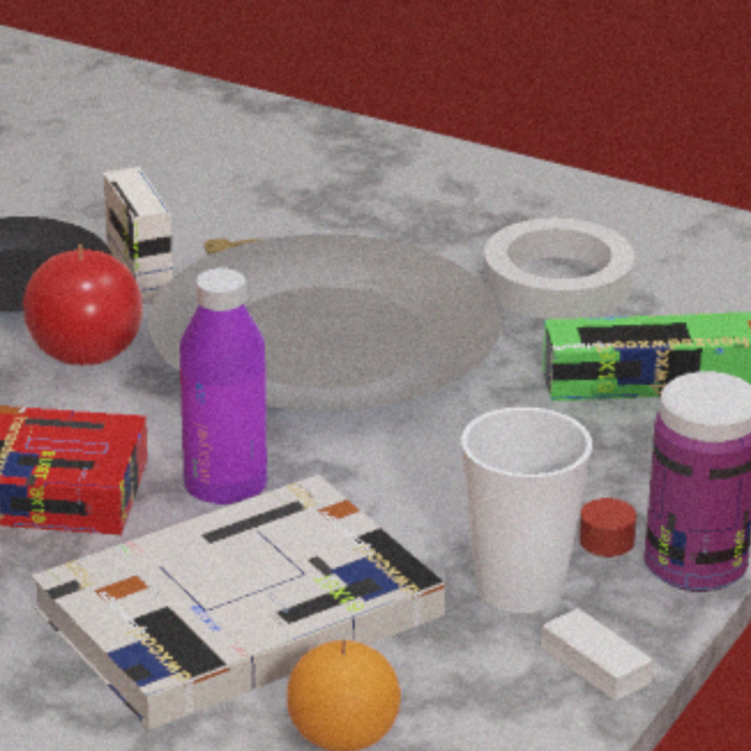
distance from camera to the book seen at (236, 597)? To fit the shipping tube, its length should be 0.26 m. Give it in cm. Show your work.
True size ≈ 20.8 cm
Opposite edges: (81, 656), (390, 537)
Size in pixels = √((390 − 81)² + (656 − 537)²) = 331 px
Focal length ≈ 2760 px
Depth = focal length × true size / size in pixels = 2760 × 20.8 / 331 = 173.4 cm
